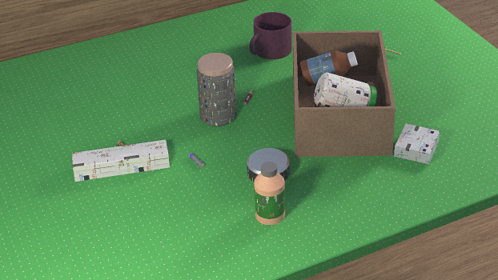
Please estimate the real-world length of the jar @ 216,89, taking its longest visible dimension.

0.5 ft end to end.

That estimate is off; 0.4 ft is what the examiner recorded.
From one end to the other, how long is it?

0.4 ft, as you mentioned.

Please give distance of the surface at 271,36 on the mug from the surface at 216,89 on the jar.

It comes to 0.7 ft.

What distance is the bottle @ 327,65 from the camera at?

5.1 ft from the camera.

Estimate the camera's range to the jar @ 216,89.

The camera is 5 ft from the jar @ 216,89.

